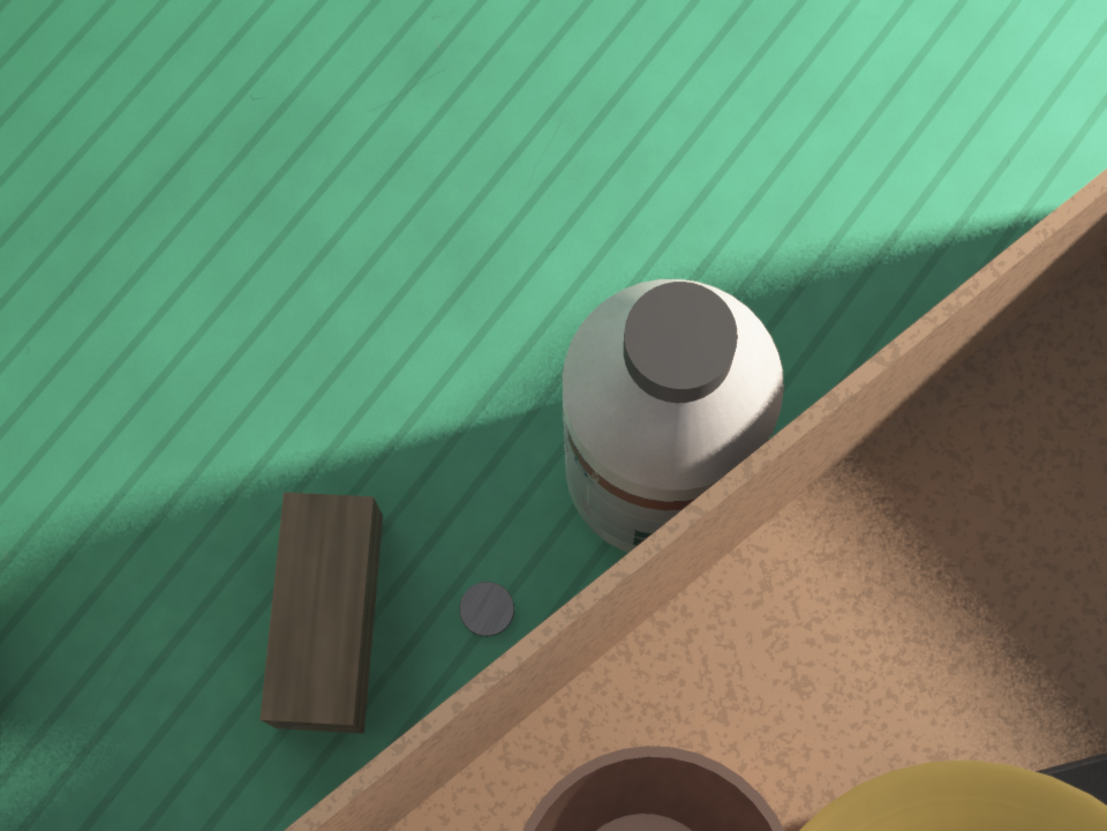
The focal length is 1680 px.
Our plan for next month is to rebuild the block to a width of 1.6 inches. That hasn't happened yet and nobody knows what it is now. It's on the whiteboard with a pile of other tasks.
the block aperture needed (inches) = 1.3
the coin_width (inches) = 0.7
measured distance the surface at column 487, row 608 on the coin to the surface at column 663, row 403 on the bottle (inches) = 5.4
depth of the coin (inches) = 22.2
